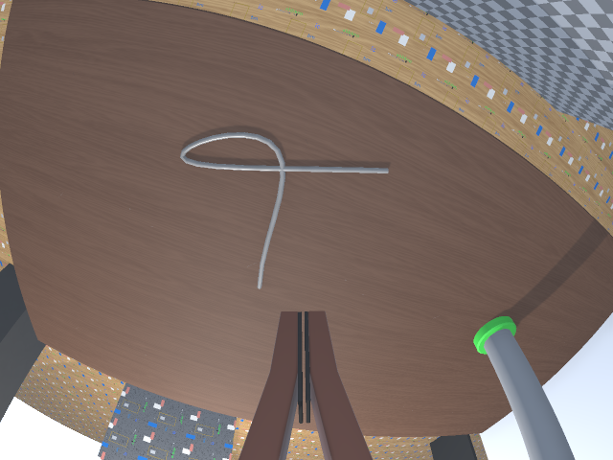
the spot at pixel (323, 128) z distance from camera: 12.5 in
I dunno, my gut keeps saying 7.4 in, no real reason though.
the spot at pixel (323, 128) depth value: 12.5 in
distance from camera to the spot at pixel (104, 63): 10.5 in
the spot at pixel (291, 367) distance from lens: 3.1 in
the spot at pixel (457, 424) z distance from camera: 28 in
